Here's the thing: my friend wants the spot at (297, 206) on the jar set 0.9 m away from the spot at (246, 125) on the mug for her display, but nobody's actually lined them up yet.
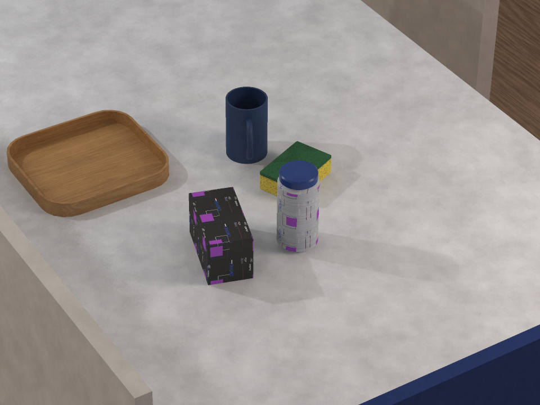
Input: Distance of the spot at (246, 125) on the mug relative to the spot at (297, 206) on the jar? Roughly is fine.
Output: 0.2 m
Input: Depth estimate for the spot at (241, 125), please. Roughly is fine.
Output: 2.8 m
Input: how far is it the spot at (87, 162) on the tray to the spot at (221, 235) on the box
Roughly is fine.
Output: 0.4 m
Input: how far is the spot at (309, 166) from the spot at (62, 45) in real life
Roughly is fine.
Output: 0.7 m
